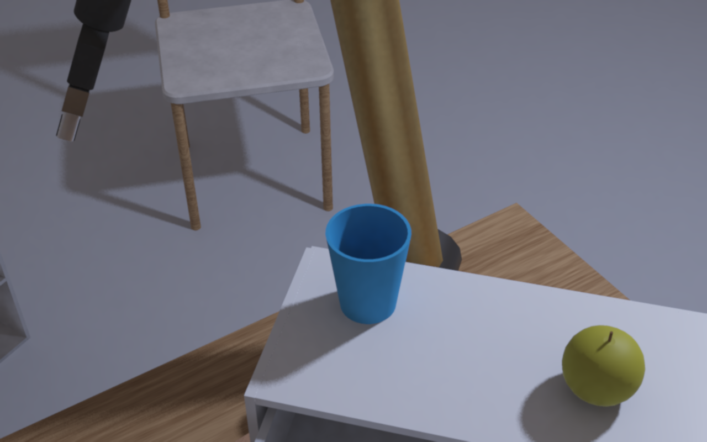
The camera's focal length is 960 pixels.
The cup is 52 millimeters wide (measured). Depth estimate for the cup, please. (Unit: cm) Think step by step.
Actual span = 5.2 cm, as given
Endpoints: (330, 255), (403, 271)
Span in pixels = sqrt((403 - 330)^2 + (271 - 255)^2) = 75 px
Depth = focal length * actual span / span in pixels = 960 * 5.2 / 75 = 66.6 cm
